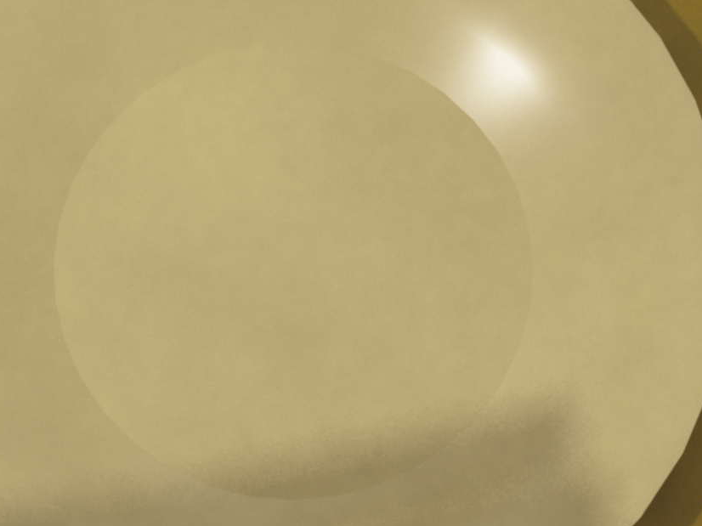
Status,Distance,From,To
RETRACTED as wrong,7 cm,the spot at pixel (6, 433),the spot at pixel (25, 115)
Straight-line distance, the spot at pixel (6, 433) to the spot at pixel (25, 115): 7.8 cm.
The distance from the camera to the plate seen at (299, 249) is 47.9 cm.
